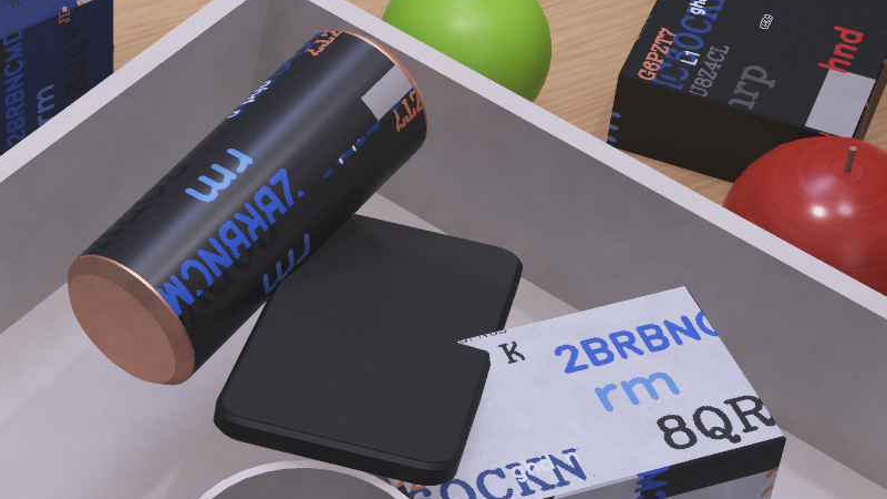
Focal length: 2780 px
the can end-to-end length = 140 millimetres.
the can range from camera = 895 millimetres.
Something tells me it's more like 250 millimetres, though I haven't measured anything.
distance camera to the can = 895 millimetres.
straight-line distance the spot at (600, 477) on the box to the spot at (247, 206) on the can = 144 millimetres.
